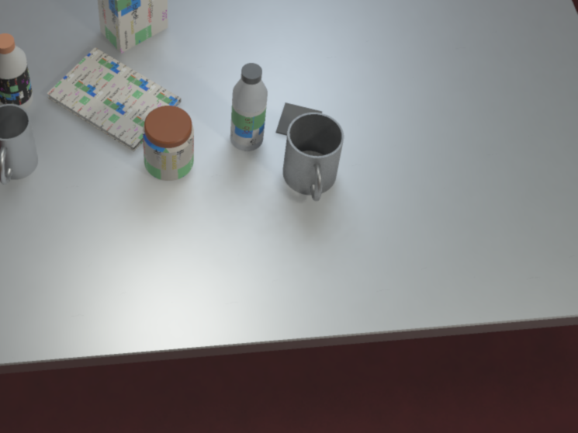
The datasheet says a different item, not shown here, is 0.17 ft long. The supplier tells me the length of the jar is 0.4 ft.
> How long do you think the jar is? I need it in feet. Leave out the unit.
0.4
